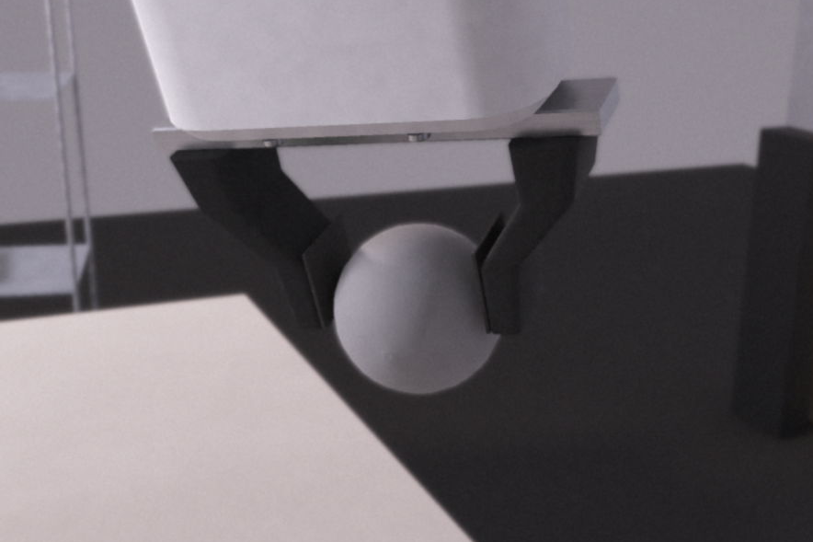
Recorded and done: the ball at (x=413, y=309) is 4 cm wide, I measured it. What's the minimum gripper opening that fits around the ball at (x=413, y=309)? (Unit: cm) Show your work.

True span = 4.0 cm, as given
Answer: 4.0 cm
